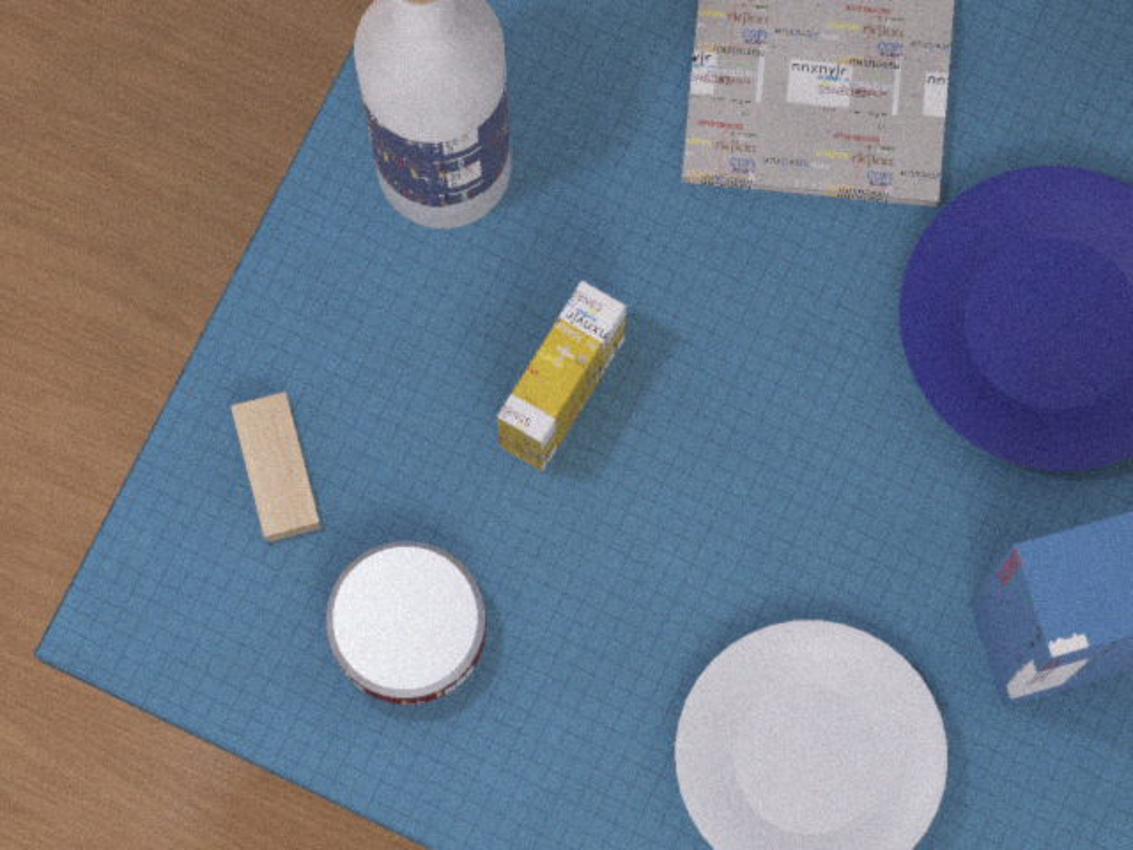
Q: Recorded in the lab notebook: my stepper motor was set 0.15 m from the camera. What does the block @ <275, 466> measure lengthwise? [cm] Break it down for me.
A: Depth ≈ 164.6 cm
Opposite edges: (258, 398), (293, 534)
Apparent span = √((293 − 258)² + (534 − 398)²) = 140 px
Focal length ≈ 3010 px
True span = depth × apparent span ÷ focal length = 164.6 × 140 ÷ 3010 = 7.7 cm
